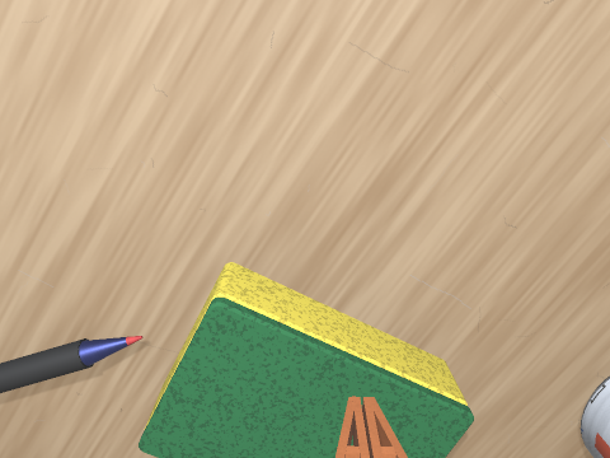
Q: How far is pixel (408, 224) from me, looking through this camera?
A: Estimated at 188mm.
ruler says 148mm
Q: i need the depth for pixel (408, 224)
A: No need to estimate: it's 148mm.
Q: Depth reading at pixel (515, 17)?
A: That's 129mm.
